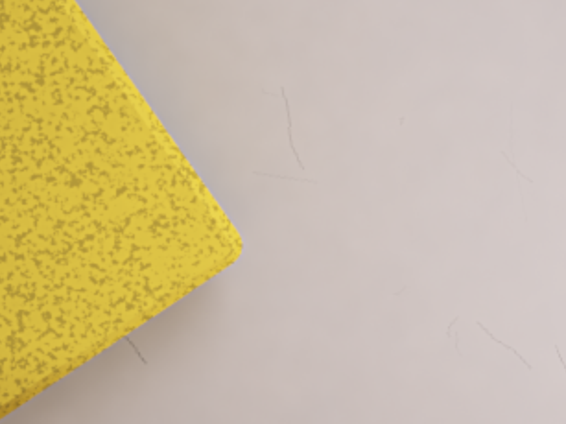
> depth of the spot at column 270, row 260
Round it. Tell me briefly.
That's 0.16 m.
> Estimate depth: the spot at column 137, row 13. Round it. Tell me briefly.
About 0.16 m from the camera.
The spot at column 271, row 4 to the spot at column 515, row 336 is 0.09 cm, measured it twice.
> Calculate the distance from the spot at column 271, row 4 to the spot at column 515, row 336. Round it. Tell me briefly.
I think there's been a mix-up: it looks like 0.09 m, not 0.09 cm.
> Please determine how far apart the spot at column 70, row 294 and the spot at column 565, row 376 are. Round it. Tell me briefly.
The distance is about 0.11 m.
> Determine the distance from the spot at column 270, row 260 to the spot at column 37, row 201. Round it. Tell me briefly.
Close to 0.05 m.
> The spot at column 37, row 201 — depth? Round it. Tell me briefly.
Depth: 0.13 m.
